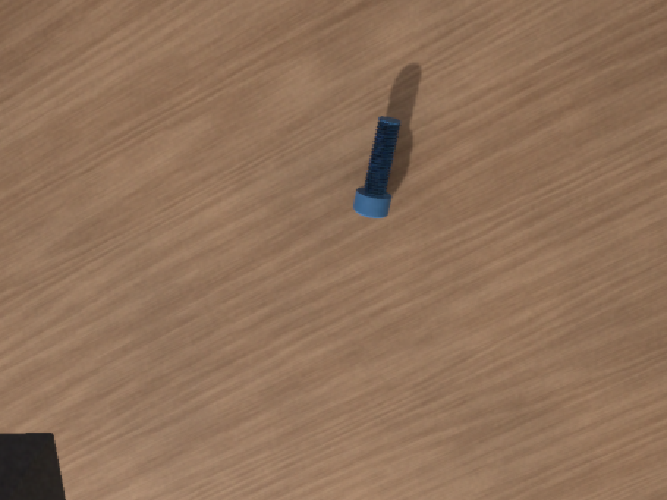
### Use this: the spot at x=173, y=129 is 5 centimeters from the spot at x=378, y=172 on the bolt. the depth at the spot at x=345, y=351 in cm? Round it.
That's 22 centimeters.

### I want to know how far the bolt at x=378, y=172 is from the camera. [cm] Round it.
Depth: 20 centimeters.

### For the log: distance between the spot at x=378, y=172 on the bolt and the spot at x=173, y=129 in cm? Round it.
Straight line: 5 centimeters.

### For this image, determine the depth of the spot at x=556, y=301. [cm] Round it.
It's 21 centimeters away.

